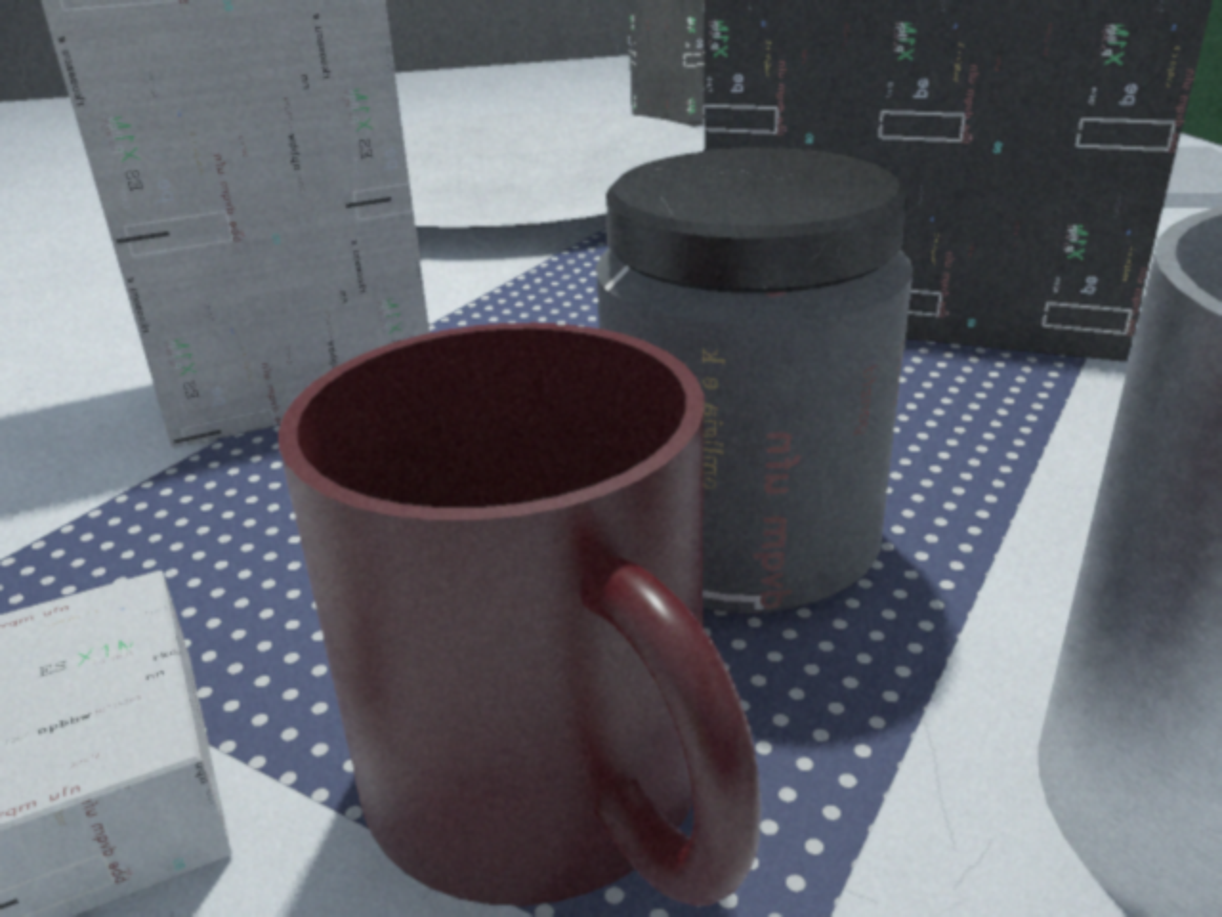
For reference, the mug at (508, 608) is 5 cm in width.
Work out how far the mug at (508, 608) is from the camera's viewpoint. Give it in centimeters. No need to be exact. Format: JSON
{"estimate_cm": 12}
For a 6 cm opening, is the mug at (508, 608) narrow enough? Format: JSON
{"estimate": true}
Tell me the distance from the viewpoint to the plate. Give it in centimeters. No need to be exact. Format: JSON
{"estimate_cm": 49}
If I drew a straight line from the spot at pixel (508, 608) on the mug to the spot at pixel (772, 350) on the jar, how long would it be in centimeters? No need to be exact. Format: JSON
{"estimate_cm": 7}
